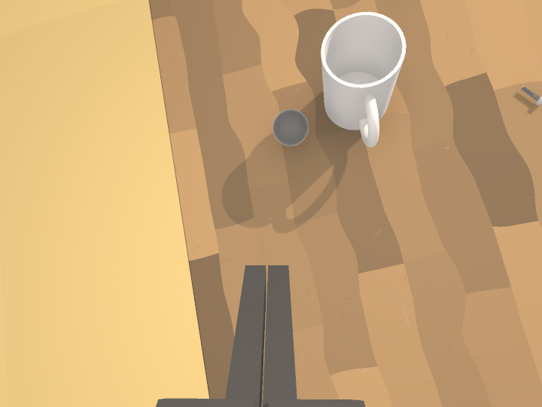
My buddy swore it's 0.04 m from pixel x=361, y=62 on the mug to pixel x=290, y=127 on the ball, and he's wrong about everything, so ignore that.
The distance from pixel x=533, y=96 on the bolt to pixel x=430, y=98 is 0.1 m.
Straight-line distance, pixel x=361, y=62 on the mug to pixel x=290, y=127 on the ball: 0.11 m.
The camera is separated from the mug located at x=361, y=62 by 0.37 m.
